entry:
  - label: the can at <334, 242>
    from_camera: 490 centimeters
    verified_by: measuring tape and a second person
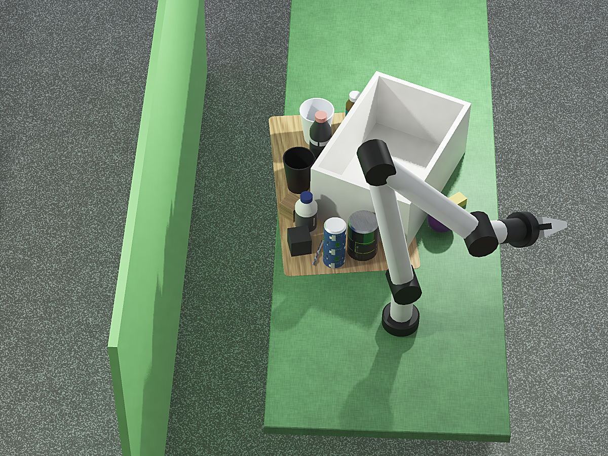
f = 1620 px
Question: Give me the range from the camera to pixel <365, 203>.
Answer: about 498 centimeters

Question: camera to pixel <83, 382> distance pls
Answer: about 591 centimeters

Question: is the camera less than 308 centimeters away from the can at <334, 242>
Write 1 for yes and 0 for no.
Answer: 0

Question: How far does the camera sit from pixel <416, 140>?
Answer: about 536 centimeters

